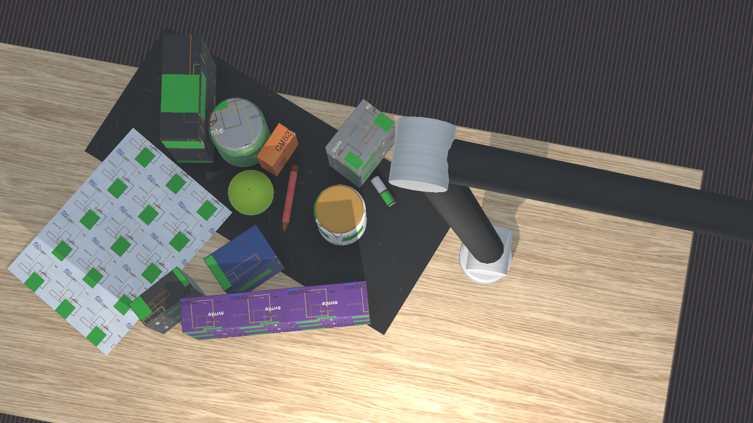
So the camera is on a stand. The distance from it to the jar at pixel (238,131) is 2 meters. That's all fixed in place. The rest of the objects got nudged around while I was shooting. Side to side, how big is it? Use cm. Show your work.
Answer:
Distance from the camera ~ 200.0 cm, as given
Edge pixels: (214, 144), (264, 119)
Size in the image = sqrt((264 - 214)**2 + (144 - 119)**2) = 56 px
Focal length ~ 1540 px
Real size = distance from the camera * size in the image / focal length = 200.0 * 56 / 1540 = 7.3 cm
